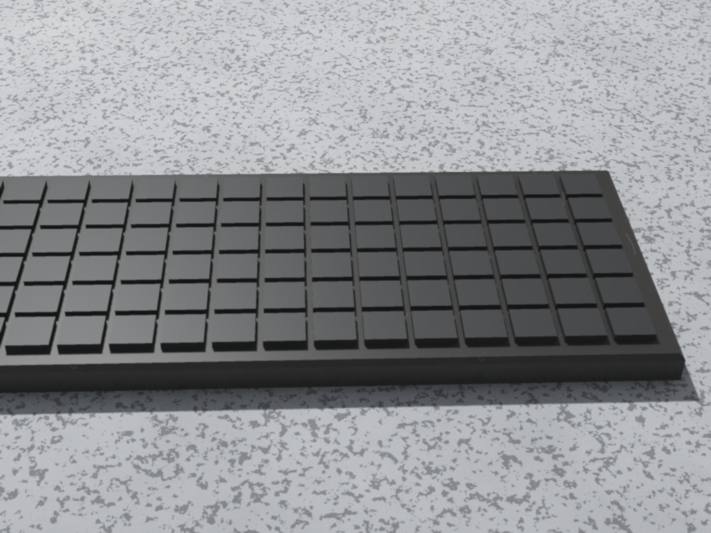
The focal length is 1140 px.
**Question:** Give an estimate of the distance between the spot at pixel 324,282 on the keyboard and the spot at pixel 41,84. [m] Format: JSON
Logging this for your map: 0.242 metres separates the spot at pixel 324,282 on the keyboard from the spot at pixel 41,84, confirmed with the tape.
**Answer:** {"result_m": 0.242}

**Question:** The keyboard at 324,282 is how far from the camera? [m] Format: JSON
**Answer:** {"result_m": 0.452}

